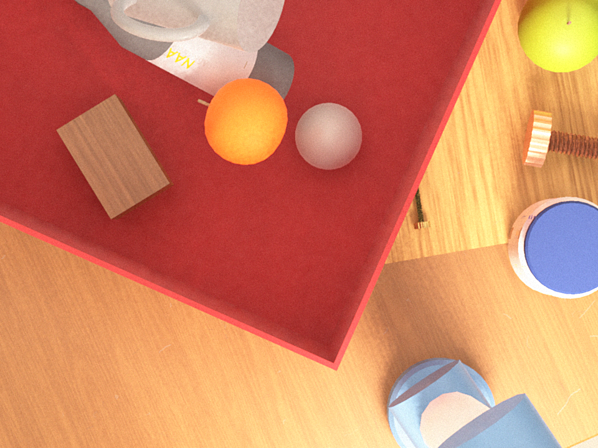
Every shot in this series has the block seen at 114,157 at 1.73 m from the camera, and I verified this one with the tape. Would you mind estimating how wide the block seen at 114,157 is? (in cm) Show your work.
Depth = 173.0 cm (given)
Edge pixels: (85, 175), (145, 138)
Apparent size = sqrt((145 - 85)**2 + (175 - 138)**2) = 70 px
Focal length ~ 1960 px
Actual size = depth * apparent size / focal length = 173.0 * 70 / 1960 = 6.2 cm
